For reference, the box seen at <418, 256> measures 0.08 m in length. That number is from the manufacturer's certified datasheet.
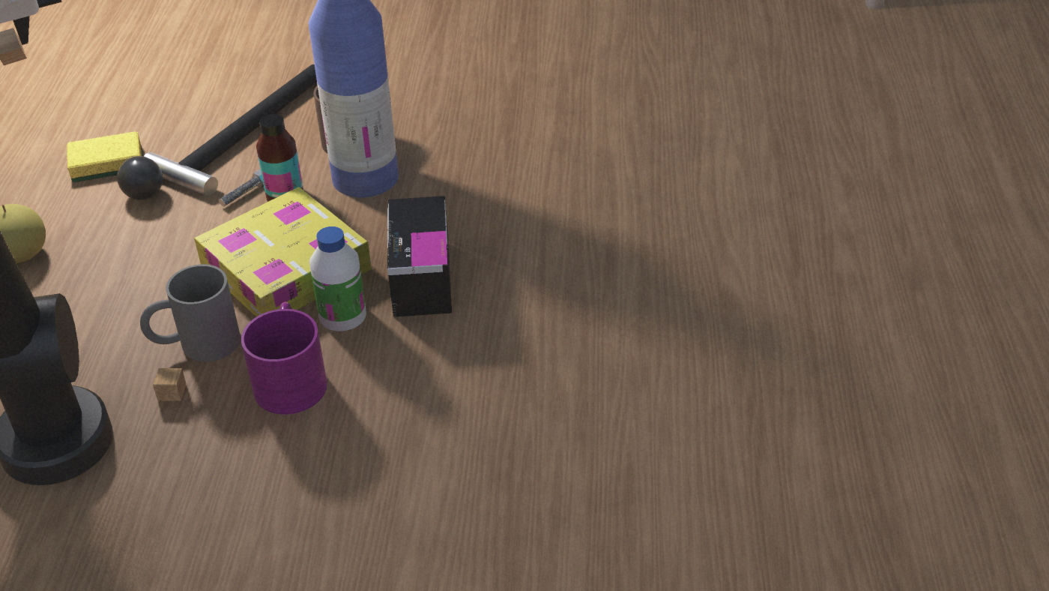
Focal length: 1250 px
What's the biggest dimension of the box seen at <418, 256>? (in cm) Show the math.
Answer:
Real span ≈ 8.0 cm (your figure)
No estimate is needed, so the answer is 8.0 cm.
